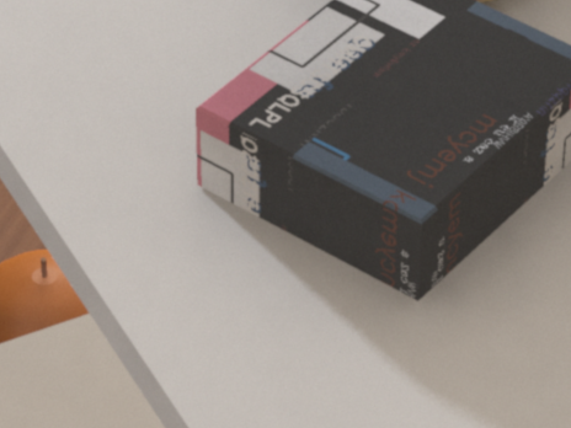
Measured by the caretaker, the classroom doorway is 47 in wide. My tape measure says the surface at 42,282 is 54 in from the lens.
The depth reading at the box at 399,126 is 32 in.
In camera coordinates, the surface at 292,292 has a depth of 32 in.
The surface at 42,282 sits 54 in from the camera.
